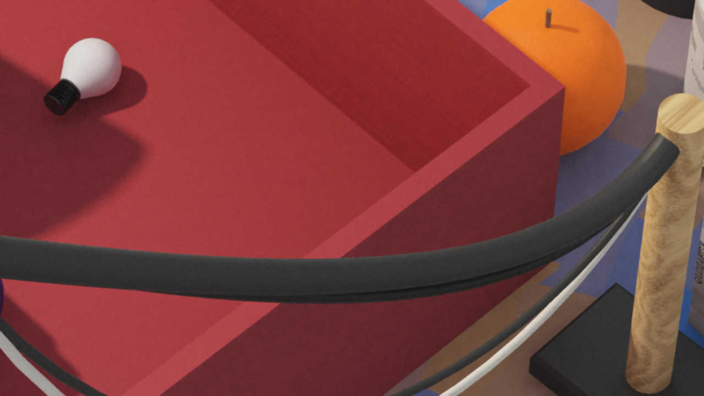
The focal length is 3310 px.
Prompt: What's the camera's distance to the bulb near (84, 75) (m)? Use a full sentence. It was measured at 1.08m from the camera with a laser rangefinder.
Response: In camera coordinates, the bulb near (84, 75) has a depth of 1.08m.

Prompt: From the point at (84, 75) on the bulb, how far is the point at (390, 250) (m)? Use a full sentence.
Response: As the crow flies, the point at (84, 75) on the bulb to the point at (390, 250) is 0.16m.

